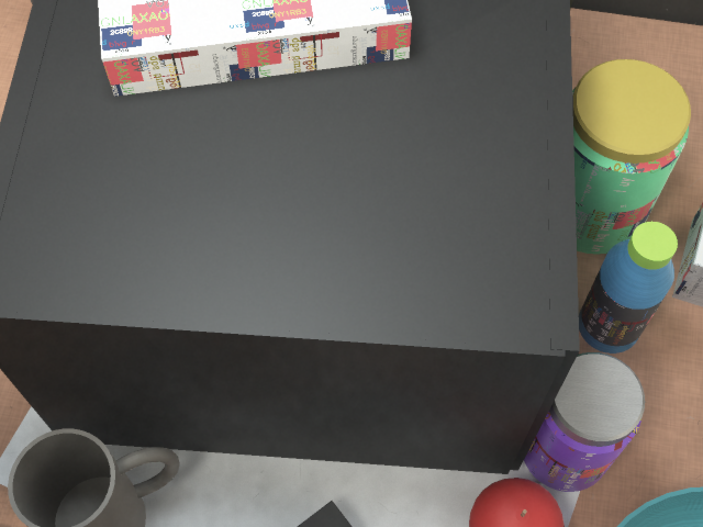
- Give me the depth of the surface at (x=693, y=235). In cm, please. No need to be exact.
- About 83cm from the camera.
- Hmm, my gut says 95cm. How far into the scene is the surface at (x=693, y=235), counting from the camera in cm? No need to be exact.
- 83cm from the camera.
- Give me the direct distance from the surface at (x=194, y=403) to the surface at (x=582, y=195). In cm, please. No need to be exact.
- The distance is about 33cm.
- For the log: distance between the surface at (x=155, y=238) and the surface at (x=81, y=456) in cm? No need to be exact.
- Around 20cm, point to point.
